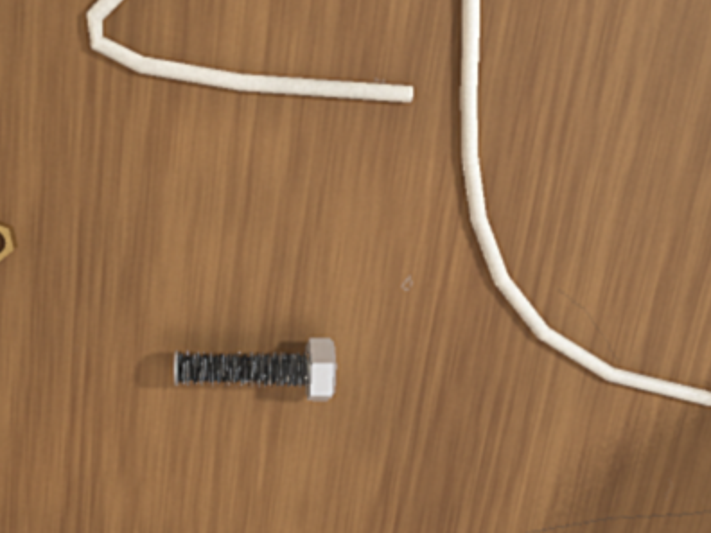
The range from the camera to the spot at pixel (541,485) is 25 cm.
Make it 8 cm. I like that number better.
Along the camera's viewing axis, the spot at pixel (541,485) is 25 cm out.
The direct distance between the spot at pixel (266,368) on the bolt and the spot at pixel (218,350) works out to 2 cm.
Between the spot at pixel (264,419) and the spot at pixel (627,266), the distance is 11 cm.
